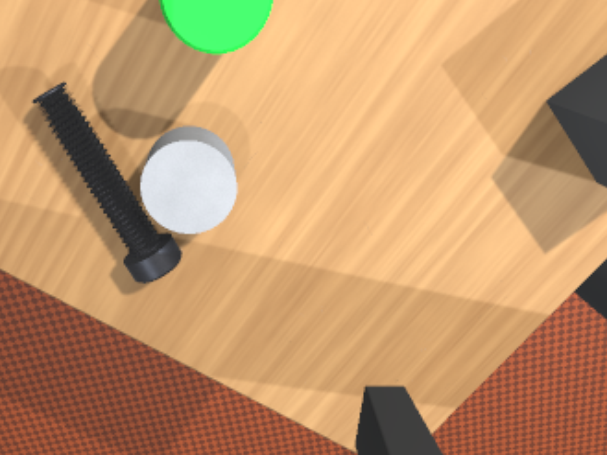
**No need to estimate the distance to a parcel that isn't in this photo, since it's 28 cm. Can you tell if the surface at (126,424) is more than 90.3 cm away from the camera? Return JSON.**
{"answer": true}

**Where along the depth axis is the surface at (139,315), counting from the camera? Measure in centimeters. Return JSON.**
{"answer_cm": 36.9}

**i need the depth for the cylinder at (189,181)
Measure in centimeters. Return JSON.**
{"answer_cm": 31}

